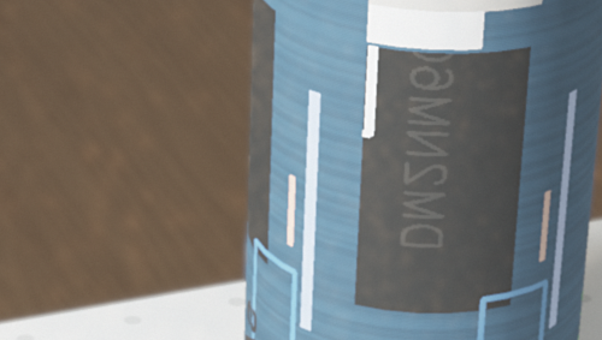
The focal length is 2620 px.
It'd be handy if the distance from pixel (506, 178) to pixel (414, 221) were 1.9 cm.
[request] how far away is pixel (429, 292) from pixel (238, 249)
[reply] Approx. 174.3 cm.
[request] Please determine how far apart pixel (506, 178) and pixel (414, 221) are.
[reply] Approx. 1.8 cm.
